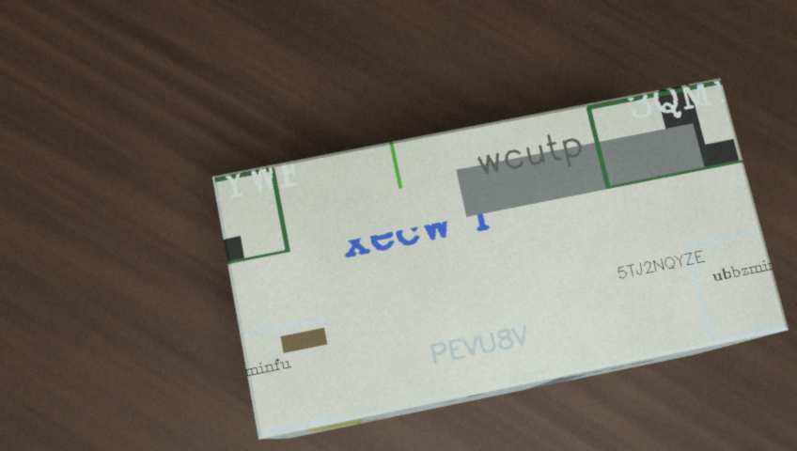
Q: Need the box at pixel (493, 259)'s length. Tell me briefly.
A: around 119 mm
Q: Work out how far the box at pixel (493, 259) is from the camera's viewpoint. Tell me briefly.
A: Depth: 243 mm.
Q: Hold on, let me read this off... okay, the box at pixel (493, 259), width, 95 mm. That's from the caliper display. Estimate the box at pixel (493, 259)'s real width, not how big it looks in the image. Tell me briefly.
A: 95 mm
